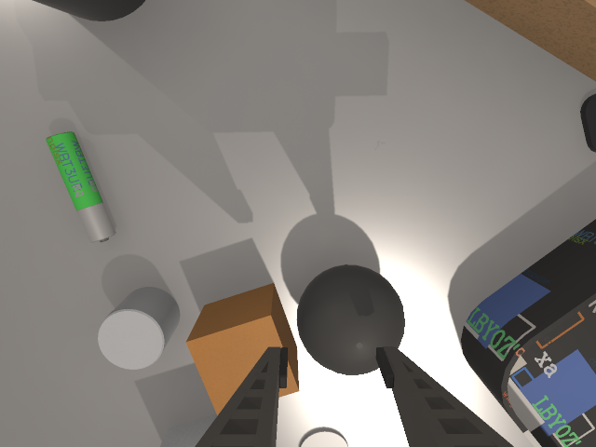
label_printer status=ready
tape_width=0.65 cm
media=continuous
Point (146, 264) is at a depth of 17.4 cm.
